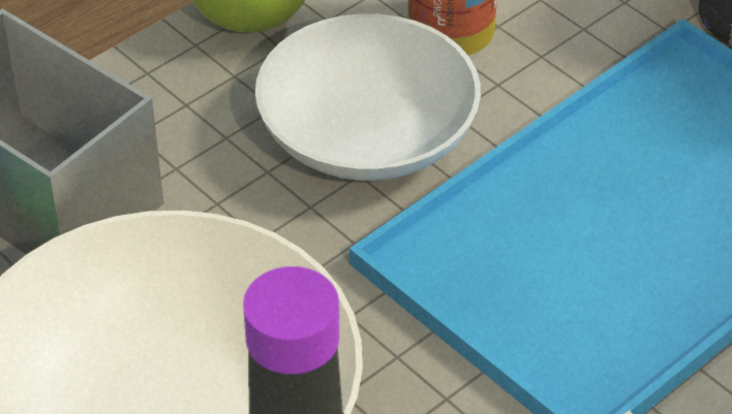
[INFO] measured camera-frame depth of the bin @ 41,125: 107 centimetres
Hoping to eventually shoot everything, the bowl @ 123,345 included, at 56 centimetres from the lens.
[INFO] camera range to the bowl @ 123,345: 97 centimetres
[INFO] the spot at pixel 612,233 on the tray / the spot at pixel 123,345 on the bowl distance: 26 centimetres
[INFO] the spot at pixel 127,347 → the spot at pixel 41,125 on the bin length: 17 centimetres
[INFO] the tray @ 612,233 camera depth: 102 centimetres
